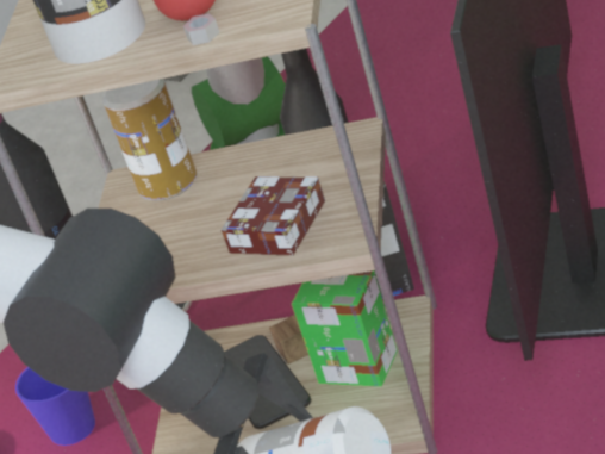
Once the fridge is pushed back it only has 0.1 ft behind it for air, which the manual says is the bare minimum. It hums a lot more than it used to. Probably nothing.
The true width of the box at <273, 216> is 0.3 ft.
